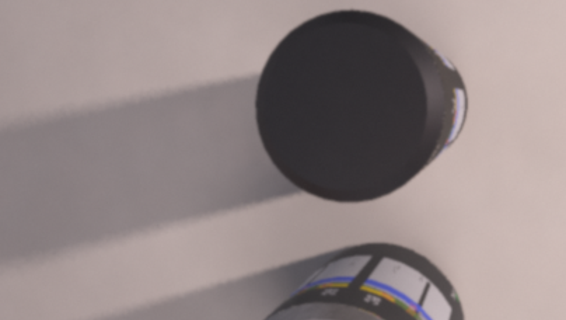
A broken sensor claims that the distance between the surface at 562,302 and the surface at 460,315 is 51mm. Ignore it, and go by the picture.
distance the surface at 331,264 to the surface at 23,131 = 191mm
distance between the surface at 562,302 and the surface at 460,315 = 46mm
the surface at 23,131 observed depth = 379mm
